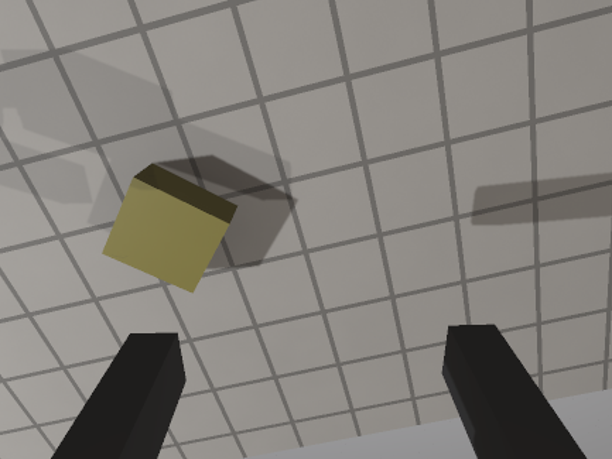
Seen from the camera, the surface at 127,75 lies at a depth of 0.15m.
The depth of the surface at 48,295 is 0.19m.
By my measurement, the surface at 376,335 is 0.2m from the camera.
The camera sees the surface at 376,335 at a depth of 0.2m.
